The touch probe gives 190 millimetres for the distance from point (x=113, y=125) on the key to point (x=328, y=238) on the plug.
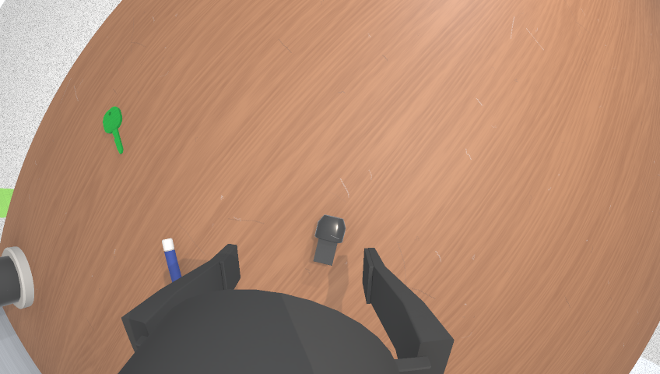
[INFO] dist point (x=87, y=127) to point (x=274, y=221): 193 millimetres
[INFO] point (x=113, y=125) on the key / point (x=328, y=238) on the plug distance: 190 millimetres
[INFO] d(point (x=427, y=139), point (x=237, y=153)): 121 millimetres
